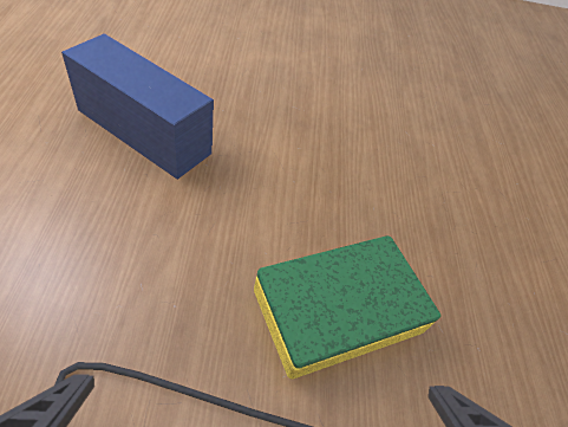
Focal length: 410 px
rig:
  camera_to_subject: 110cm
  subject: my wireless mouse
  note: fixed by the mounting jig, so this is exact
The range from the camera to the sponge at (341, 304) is 24.1cm.
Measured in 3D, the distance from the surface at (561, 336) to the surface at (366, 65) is 31.4cm.
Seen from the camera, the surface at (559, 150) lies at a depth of 41.7cm.
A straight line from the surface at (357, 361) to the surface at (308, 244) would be 8.7cm long.
